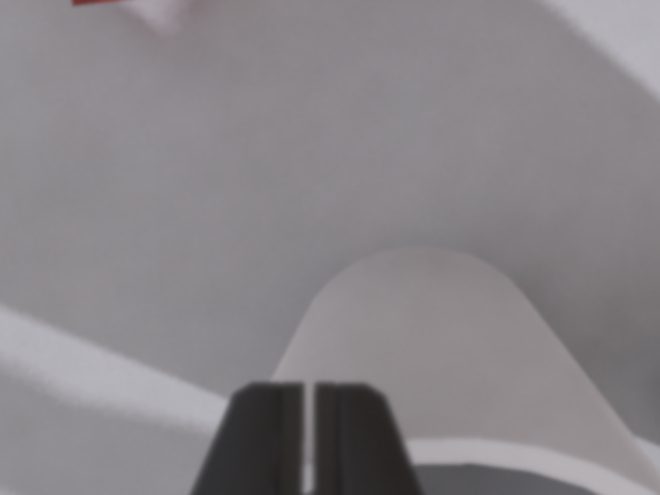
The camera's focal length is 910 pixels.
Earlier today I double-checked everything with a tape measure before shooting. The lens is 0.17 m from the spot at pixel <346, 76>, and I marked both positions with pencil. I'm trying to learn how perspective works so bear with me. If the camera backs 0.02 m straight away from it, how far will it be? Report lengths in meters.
0.19
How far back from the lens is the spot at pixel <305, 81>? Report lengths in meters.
0.171
